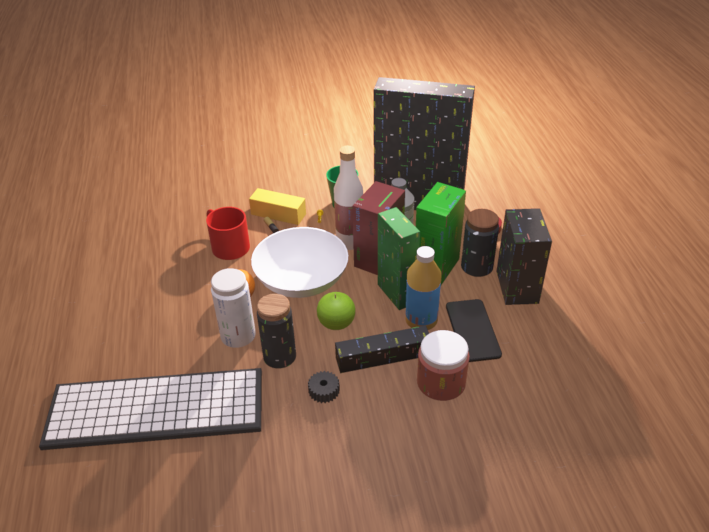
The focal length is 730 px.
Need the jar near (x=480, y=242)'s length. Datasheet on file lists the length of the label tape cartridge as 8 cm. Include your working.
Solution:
Depth: about 144.4 cm
Edges: (475, 276), (484, 208)
Size in the image = sqrt((484 - 475)^2 + (276 - 208)^2) = 69 px
Actual size = depth * size in the image / focal length = 144.4 * 69 / 730 = 13.6 cm
